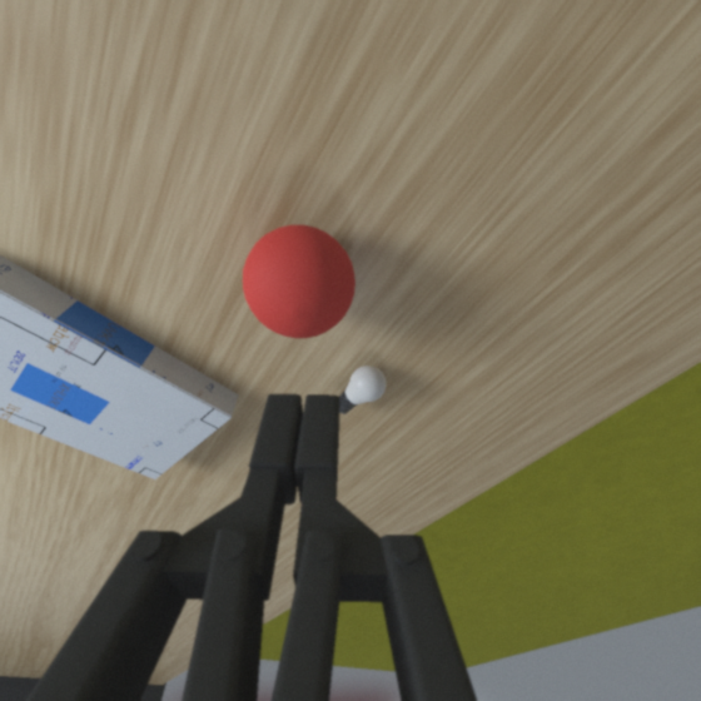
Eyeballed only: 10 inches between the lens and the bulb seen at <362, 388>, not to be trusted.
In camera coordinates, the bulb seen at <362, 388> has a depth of 11 inches.
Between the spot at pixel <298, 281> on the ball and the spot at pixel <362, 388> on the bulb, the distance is 5 inches.
